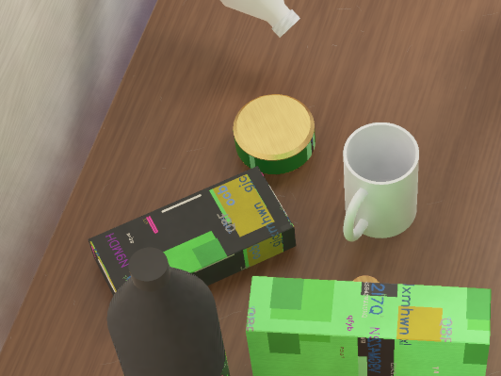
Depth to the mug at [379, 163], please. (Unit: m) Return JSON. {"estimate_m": 1.47}
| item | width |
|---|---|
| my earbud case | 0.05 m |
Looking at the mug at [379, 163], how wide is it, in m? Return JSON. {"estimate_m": 0.07}
